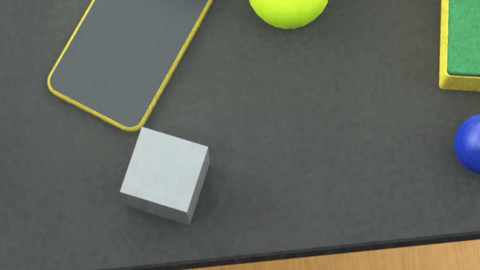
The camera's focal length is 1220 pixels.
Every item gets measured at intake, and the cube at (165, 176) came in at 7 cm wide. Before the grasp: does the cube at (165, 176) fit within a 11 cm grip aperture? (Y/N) Y
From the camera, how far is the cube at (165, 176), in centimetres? 105.8 cm
